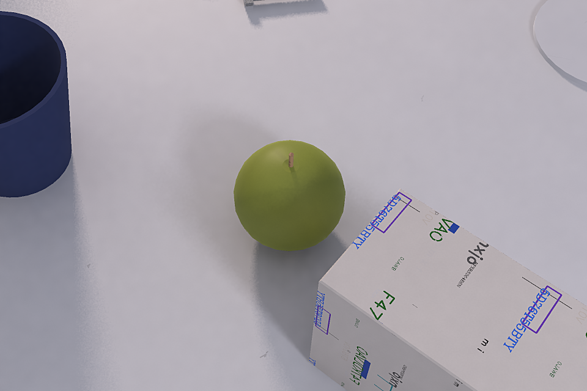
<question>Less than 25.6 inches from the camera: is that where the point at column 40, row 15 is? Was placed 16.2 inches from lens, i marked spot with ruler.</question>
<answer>Yes.</answer>
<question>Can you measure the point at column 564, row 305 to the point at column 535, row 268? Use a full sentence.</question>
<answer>A string stretched from the point at column 564, row 305 to the point at column 535, row 268 would measure 3.5 inches.</answer>
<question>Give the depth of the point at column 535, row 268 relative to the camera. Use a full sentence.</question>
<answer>Seen from the camera, the point at column 535, row 268 lies at a depth of 13.2 inches.</answer>
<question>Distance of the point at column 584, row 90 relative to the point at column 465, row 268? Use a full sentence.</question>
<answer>Going straight from the point at column 465, row 268 to the point at column 584, row 90 covers 7.2 inches.</answer>
